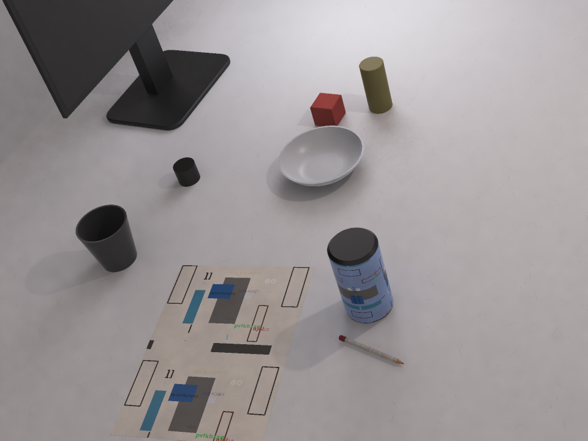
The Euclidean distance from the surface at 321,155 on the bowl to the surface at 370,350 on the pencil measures 16.3 in.
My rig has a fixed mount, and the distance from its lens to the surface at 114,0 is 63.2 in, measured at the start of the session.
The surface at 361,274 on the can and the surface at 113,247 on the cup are 16.3 in apart.
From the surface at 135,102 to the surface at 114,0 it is 8.7 in.
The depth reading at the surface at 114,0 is 63.2 in.
